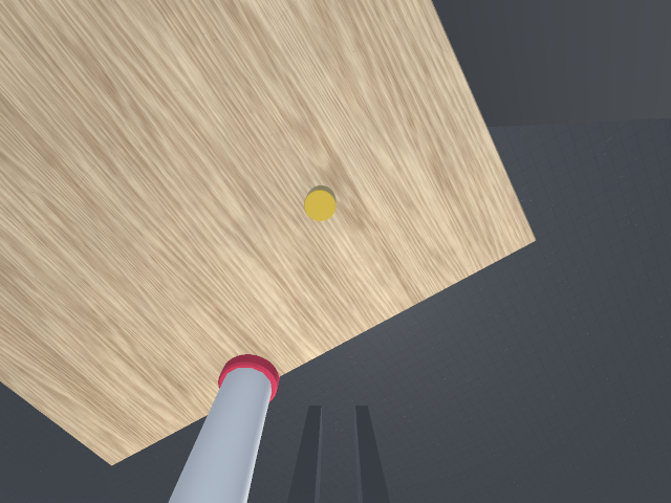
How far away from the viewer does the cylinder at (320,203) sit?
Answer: ~35.3cm
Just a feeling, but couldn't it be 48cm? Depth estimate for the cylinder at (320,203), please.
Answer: ~35.3cm
